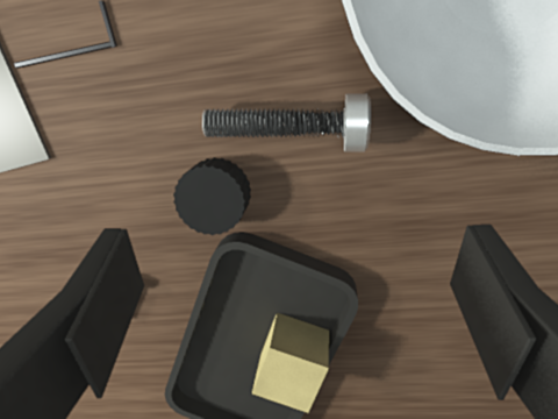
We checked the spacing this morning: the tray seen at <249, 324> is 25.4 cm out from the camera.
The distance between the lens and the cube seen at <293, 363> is 22 cm.
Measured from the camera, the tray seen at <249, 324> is 25.4 cm away.
